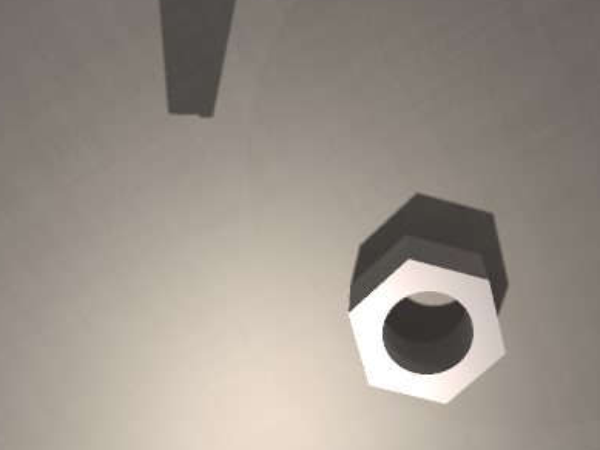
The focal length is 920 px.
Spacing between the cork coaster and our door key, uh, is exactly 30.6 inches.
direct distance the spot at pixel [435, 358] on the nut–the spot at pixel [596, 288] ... 1.3 inches
